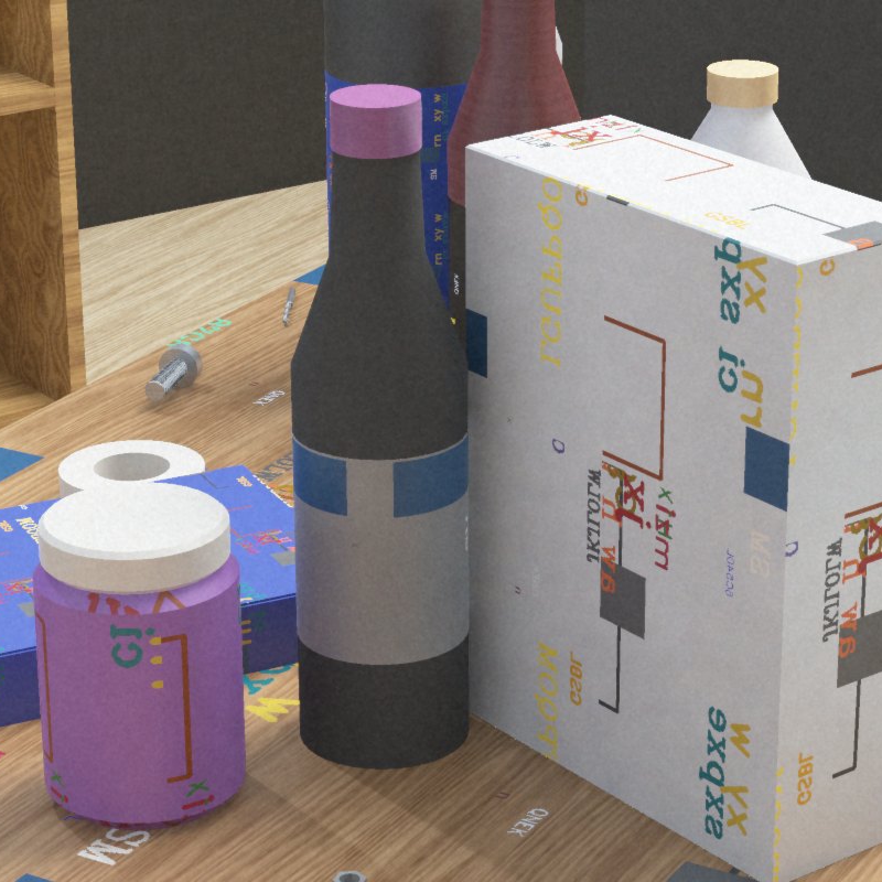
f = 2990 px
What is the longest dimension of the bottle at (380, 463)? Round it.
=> It's about 24 cm long.
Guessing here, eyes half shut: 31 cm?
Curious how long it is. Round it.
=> Around 24 cm long.
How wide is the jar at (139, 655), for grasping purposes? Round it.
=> I'd say 7 cm.
